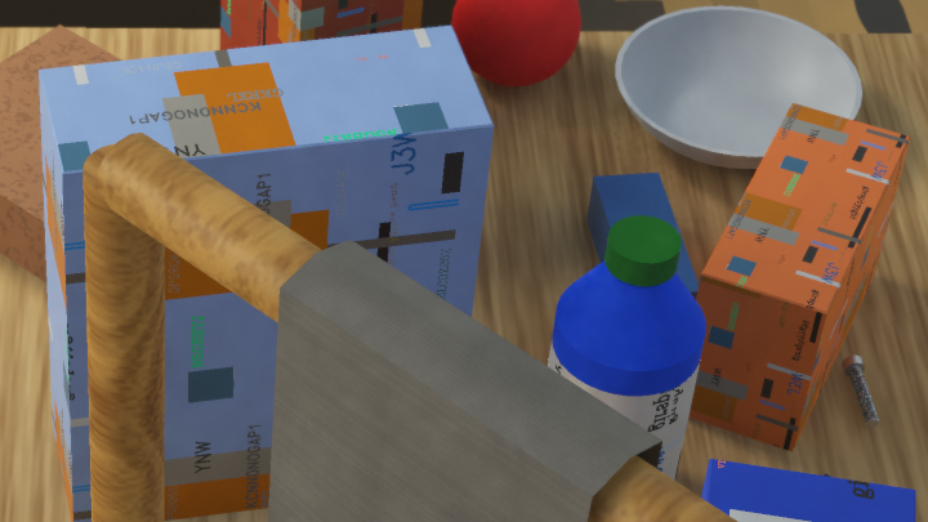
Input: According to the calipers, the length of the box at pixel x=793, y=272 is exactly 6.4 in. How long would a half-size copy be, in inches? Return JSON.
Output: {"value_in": 3.2}
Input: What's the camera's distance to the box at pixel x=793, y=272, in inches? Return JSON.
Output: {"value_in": 46.2}
